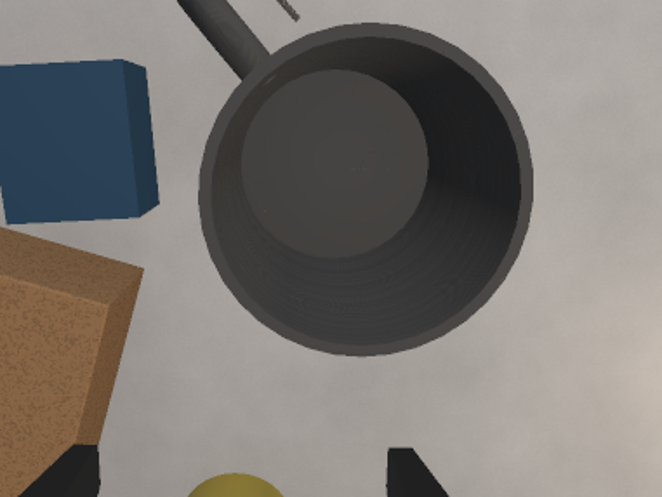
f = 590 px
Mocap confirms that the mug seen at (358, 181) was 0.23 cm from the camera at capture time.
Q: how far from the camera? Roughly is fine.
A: I think there's been a mix-up: it looks like 0.23 meters, not 0.23 cm.
